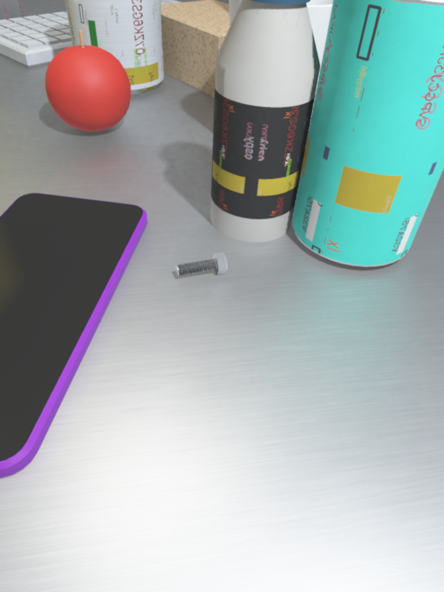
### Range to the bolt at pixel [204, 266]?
About 8.5 inches.

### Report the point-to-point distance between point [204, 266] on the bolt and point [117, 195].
About 3.6 inches, straight-line.

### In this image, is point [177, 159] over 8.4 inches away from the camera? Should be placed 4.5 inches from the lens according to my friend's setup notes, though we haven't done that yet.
Yep

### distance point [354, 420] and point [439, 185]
Somewhere around 8.2 inches.

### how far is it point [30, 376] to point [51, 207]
Just about 4.6 inches.

